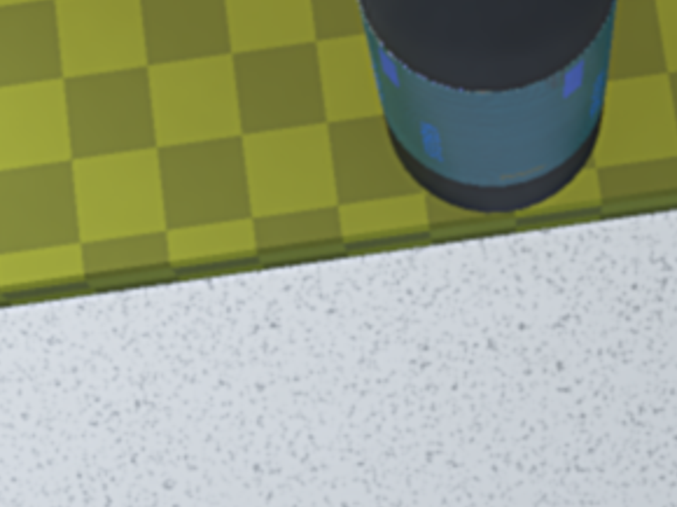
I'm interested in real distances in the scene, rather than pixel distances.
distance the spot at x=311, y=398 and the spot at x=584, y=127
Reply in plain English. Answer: About 101 cm.
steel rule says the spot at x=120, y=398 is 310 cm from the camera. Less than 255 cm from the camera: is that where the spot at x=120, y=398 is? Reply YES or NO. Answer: NO
